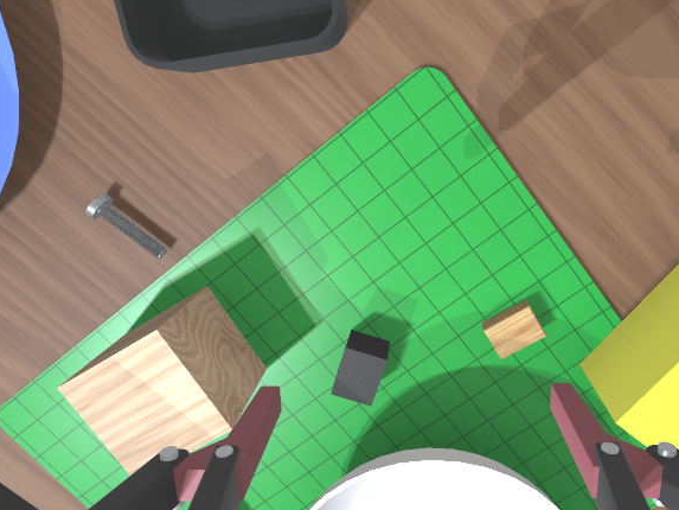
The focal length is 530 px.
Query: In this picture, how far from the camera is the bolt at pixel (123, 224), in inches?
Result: ~12.4 inches.
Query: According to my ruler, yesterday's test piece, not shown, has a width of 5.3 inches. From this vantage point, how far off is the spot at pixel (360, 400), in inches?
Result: ~12.1 inches.
